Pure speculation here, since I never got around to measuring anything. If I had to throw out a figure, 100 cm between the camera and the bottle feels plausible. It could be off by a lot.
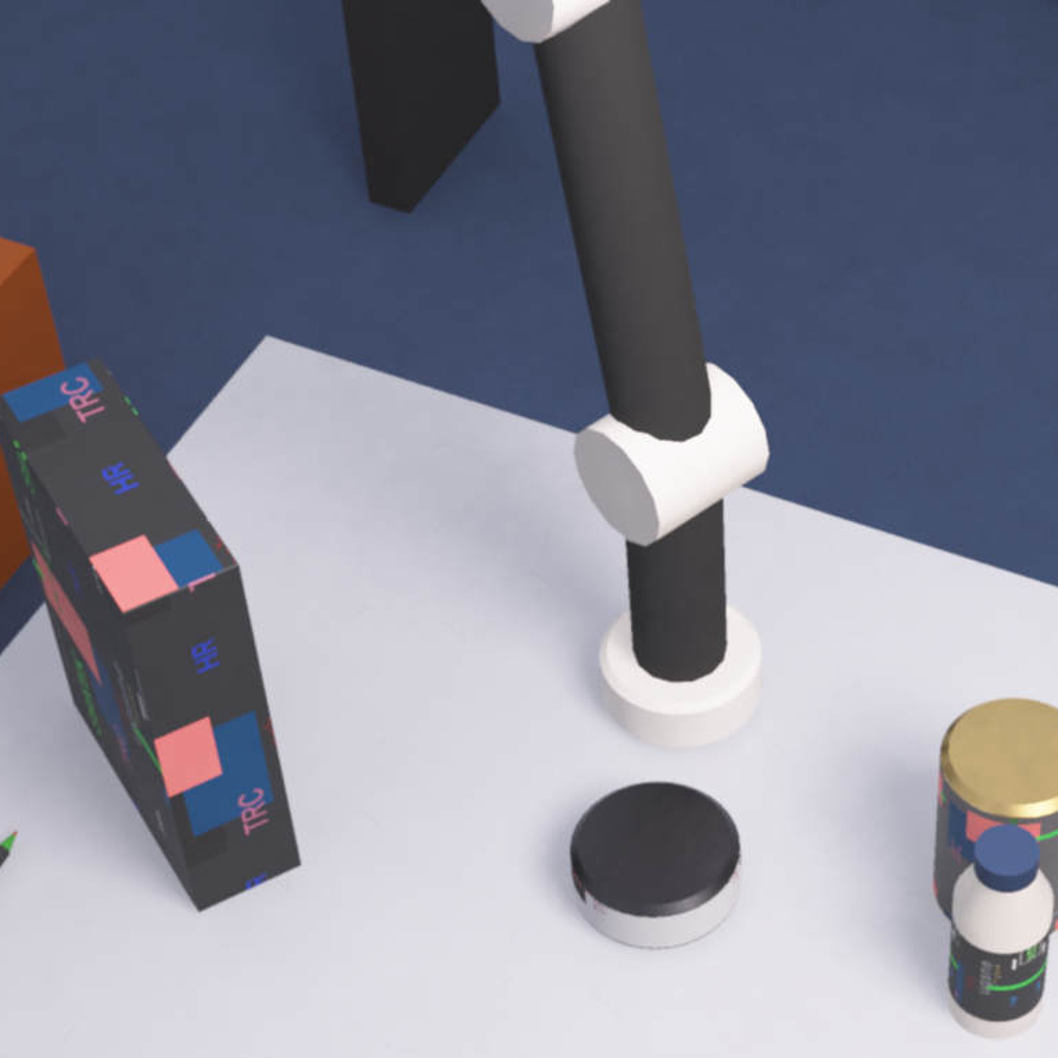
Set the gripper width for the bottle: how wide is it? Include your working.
Depth: about 137.9 cm
Opposite edges: (952, 927), (1048, 935)
Size in pixels = sqrt((1048 - 952)^2 + (935 - 927)^2) = 96 px
Focal length: about 2960 px
Real size = depth * size in pixels / focal length = 137.9 * 96 / 2960 = 4.5 cm
